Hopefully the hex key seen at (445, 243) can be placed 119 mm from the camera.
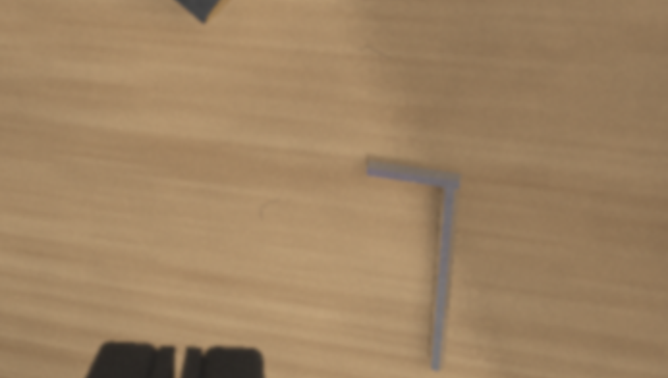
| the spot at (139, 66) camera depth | 182 mm |
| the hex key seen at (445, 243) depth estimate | 179 mm |
